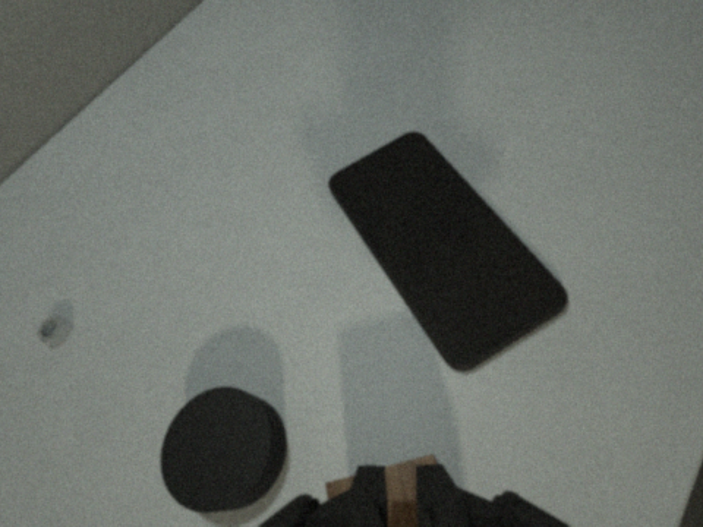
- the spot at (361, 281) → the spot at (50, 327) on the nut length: 0.205 metres
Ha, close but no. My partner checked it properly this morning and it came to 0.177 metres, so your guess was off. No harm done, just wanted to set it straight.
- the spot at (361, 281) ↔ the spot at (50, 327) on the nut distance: 0.177 metres
